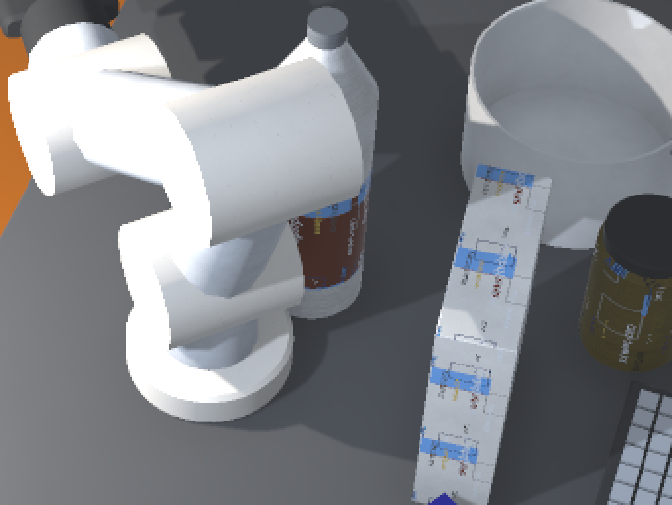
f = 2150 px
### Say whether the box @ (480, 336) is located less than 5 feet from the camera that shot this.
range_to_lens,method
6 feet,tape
no

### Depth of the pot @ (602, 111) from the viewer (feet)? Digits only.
8

